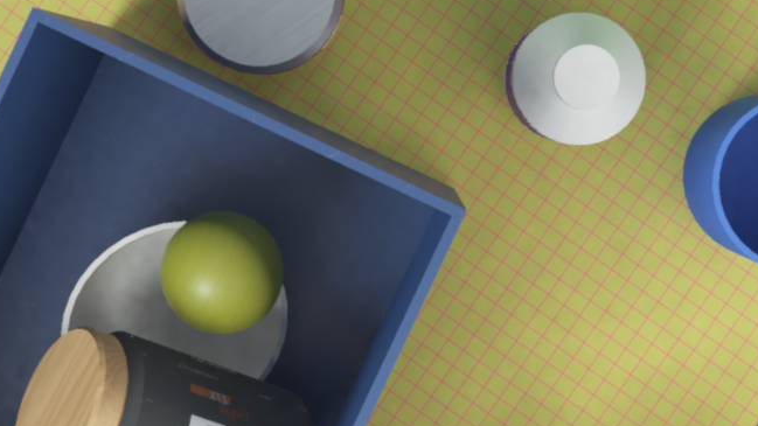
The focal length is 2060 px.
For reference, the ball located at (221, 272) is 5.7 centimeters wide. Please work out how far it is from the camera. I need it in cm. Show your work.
Physical size: about 5.7 cm (given)
Opposite edges: (160, 272), (283, 272)
Apparent size = 283 - 160 = 123 px
Depth = focal length * physical size / apparent size = 2060 * 5.7 / 123 = 95.5 cm
